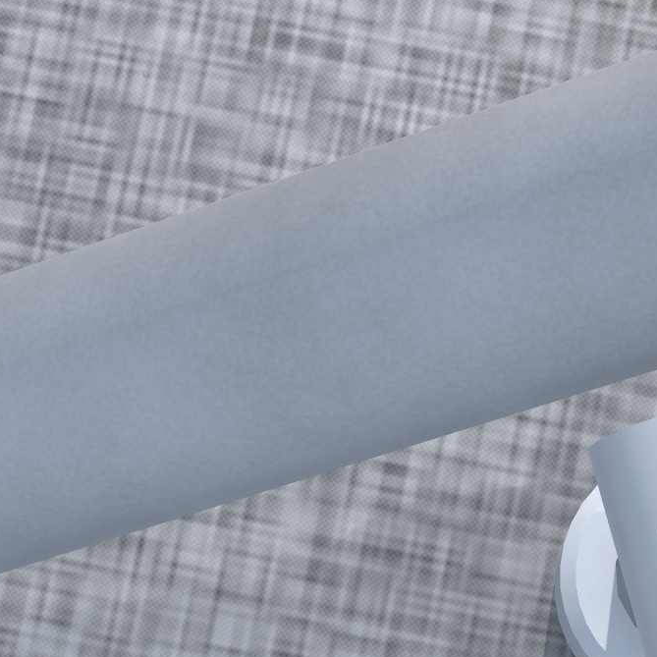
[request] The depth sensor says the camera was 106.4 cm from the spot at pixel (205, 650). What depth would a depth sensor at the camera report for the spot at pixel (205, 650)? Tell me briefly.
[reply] From what you told me, 106.4 cm.
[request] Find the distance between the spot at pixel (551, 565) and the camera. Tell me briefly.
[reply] Depth: 106.8 cm.
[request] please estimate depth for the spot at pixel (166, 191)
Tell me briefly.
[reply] That's 108.8 cm.
